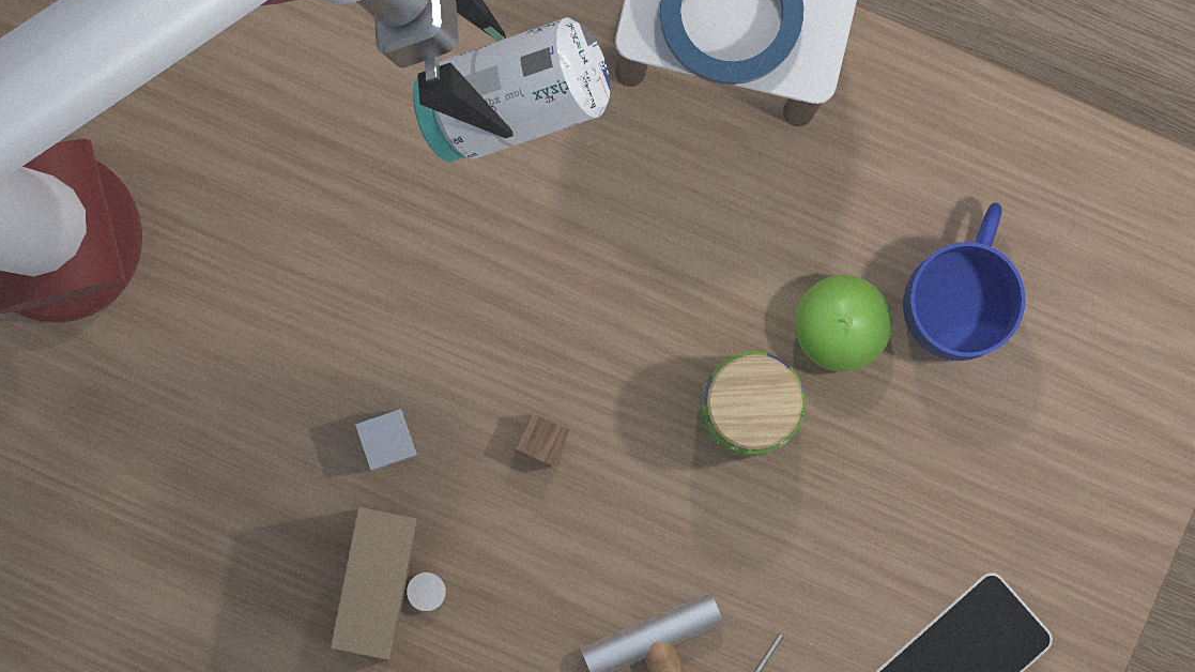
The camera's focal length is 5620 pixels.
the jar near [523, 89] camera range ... 4.01 meters
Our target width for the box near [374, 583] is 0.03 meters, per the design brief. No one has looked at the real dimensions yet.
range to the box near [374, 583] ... 4.28 meters
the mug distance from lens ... 4.38 meters
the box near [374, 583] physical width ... 0.05 meters
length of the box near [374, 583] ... 0.11 meters
